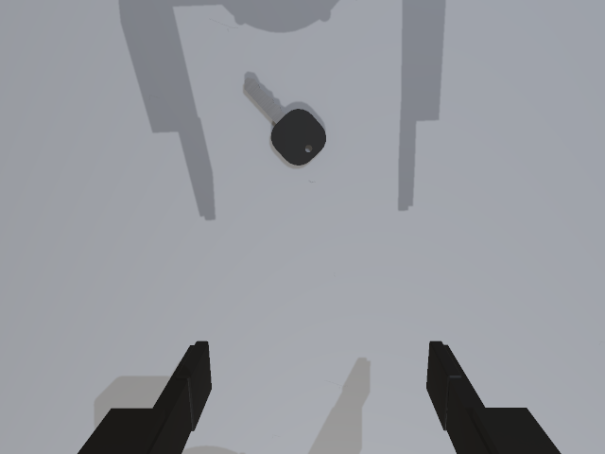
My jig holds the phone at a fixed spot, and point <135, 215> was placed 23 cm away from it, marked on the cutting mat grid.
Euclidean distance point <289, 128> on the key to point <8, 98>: 14.9 cm
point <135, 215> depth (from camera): 23 cm
